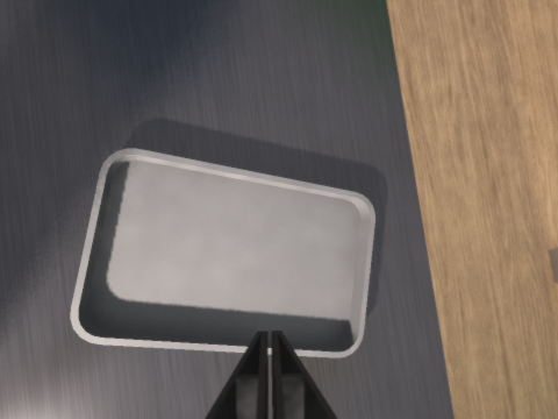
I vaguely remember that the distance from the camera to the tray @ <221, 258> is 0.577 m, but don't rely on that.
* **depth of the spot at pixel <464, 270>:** 1.322 m
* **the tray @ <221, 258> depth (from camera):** 0.251 m
